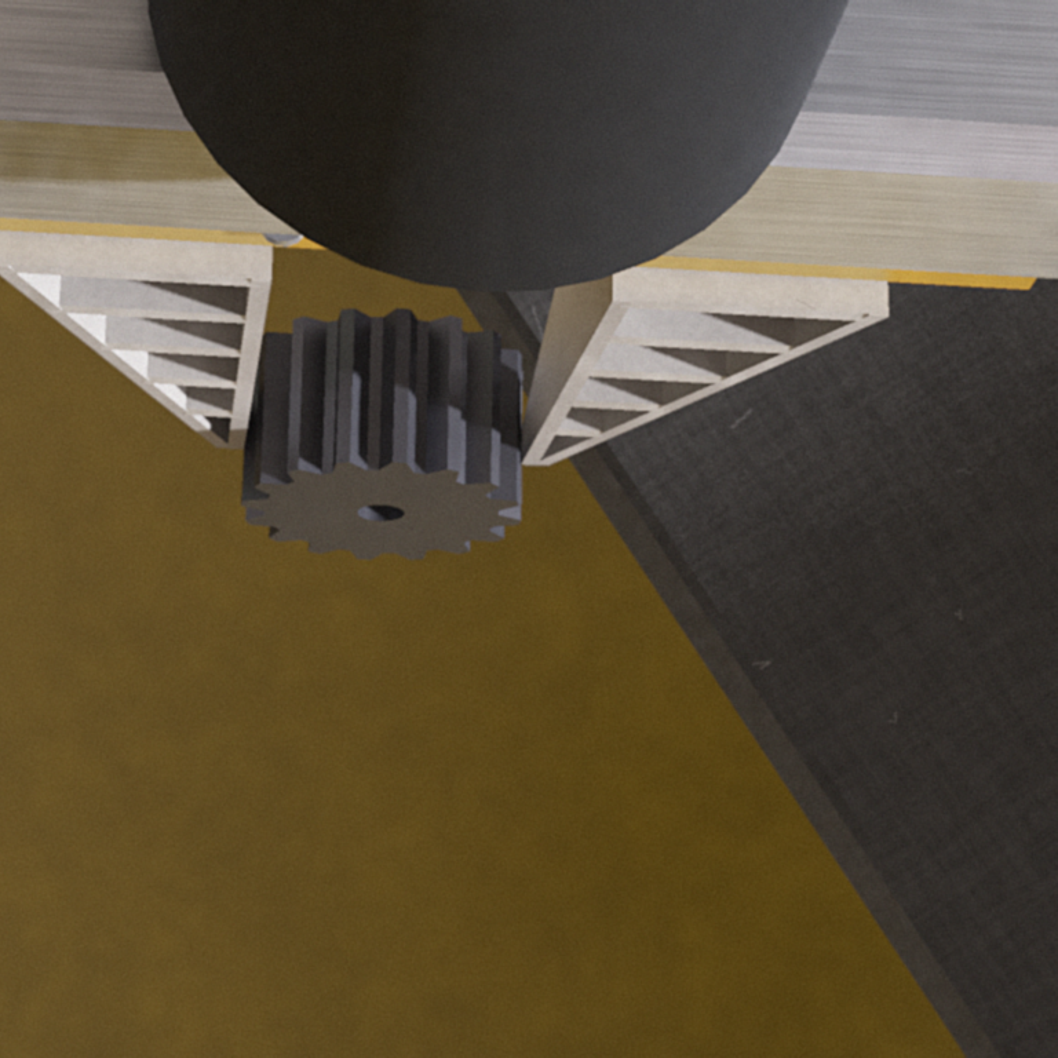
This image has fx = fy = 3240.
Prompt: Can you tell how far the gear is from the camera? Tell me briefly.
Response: Approximately 39.8 centimeters.

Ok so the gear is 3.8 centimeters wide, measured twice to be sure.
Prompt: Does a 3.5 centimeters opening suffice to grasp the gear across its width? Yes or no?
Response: No.

